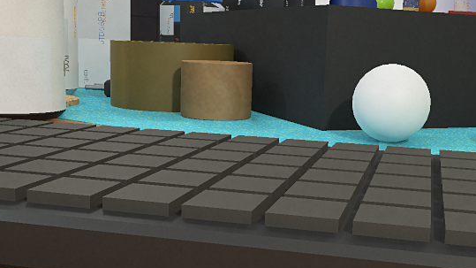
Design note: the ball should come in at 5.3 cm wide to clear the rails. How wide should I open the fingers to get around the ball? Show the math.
Depth: about 35.7 cm
Opposite edges: (363, 130), (418, 75)
Span in the image = sqrt((418 - 363)^2 + (130 - 75)^2) = 78 px
Focal length: about 670 px
Real span = depth * span in the image / focal length = 35.7 * 78 / 670 = 4.2 cm
